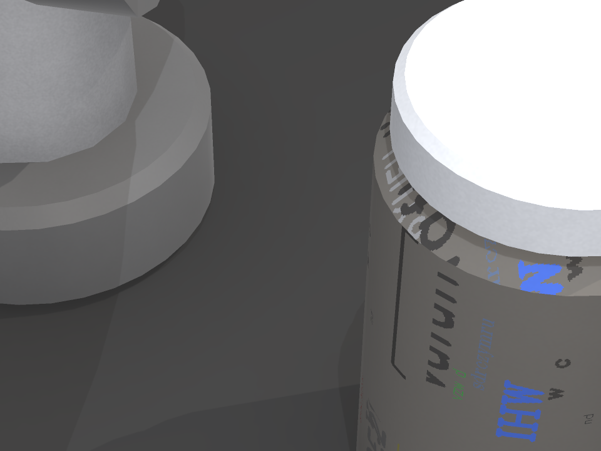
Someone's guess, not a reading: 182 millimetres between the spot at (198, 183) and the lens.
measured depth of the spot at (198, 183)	386 millimetres
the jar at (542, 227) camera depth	241 millimetres
